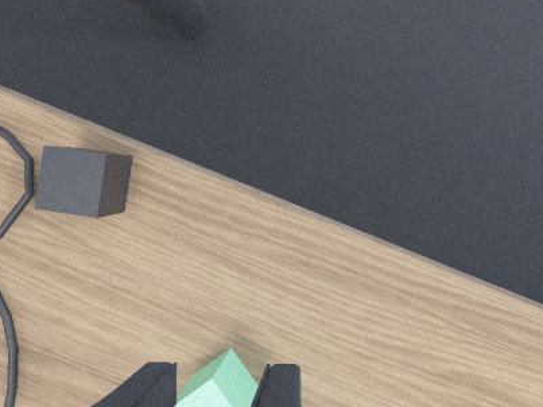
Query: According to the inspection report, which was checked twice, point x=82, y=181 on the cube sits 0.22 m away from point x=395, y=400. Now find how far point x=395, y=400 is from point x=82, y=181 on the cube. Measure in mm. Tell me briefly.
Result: Straight line: 220 millimetres.
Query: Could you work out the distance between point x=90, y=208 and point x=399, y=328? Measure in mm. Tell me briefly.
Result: Straight line: 189 millimetres.
